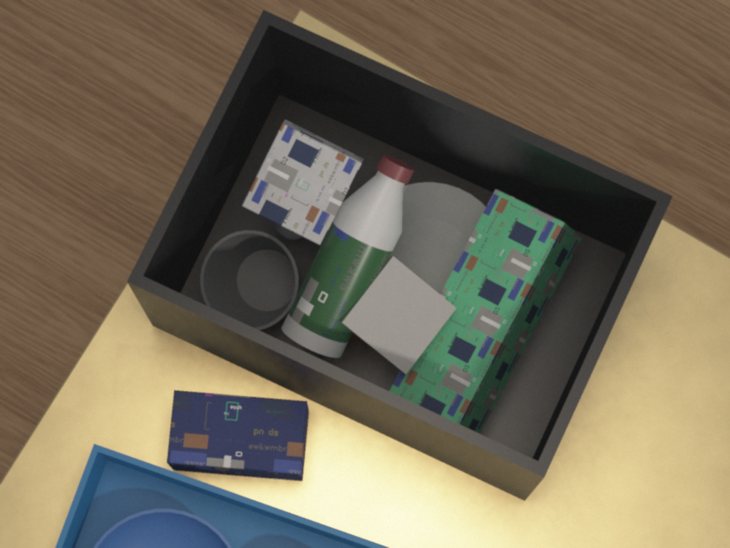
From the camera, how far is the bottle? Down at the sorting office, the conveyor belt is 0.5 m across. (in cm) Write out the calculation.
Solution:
True size ≈ 5.6 cm
Edge pixels: (324, 240), (382, 268)
Size in the image = sqrt((382 - 324)^2 + (268 - 240)^2) = 64 px
Focal length ≈ 2150 px
Depth = focal length * true size / size in the image = 2150 * 5.6 / 64 = 188.1 cm
